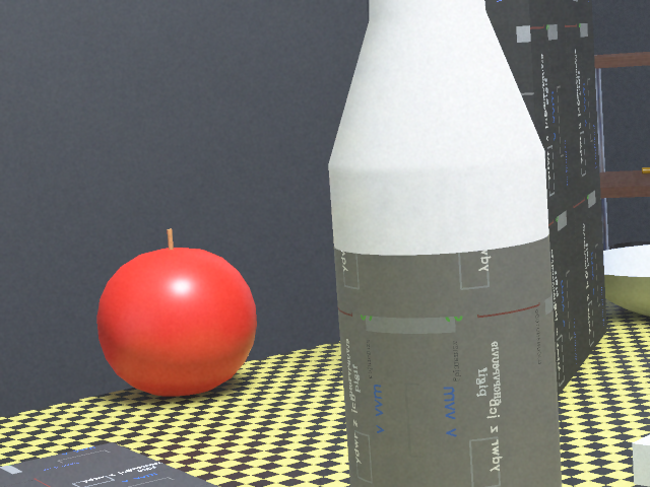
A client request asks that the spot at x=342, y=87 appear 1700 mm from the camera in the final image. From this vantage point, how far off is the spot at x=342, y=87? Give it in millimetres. 1290 mm.
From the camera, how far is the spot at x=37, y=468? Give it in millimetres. 609 mm.
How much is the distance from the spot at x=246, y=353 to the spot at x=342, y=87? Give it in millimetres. 566 mm.
